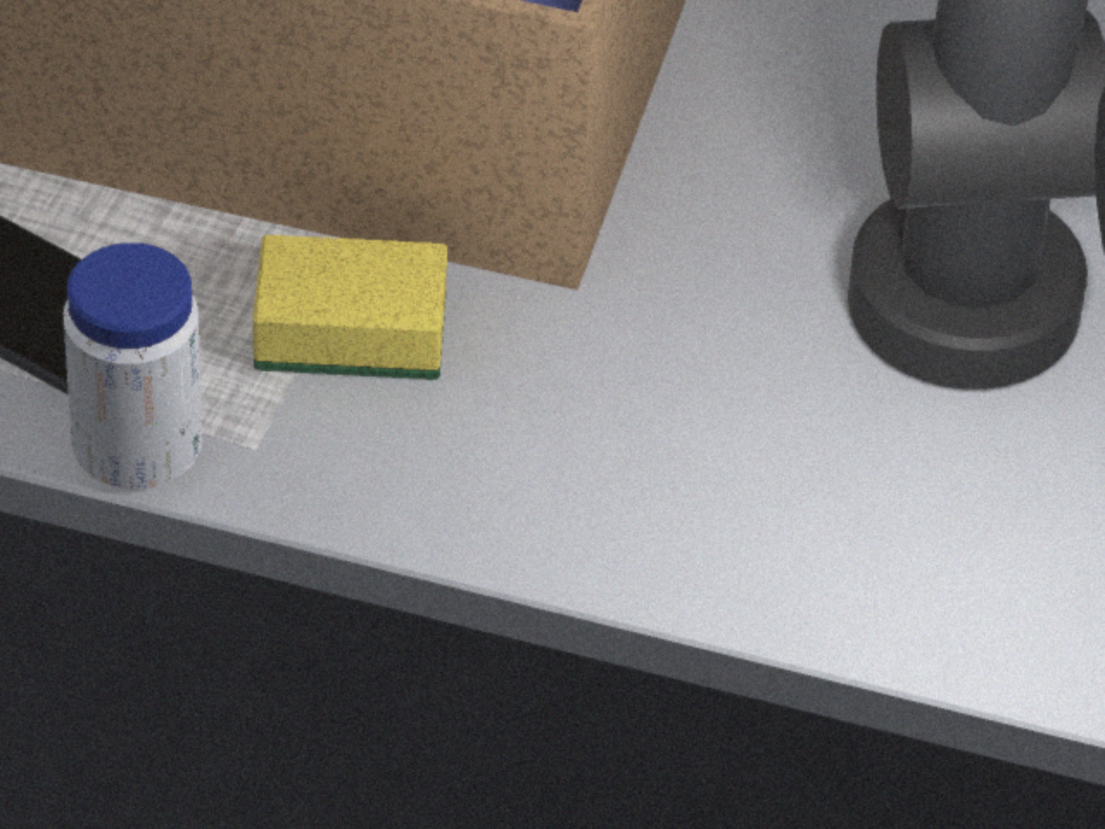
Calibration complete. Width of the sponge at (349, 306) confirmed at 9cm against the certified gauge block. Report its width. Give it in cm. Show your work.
Real span ≈ 9.0 cm (given)
No estimate is needed, so the answer is 9.0 cm.
